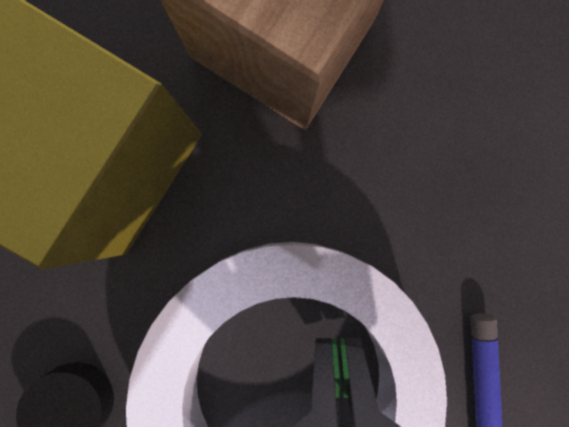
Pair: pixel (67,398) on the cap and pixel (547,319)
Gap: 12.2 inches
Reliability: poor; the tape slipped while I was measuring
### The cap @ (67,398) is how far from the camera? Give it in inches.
About 5.8 inches.

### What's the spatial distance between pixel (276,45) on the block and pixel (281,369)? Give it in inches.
About 4.9 inches.

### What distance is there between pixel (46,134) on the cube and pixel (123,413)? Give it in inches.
About 4.5 inches.

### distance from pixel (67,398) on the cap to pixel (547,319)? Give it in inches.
About 7.8 inches.

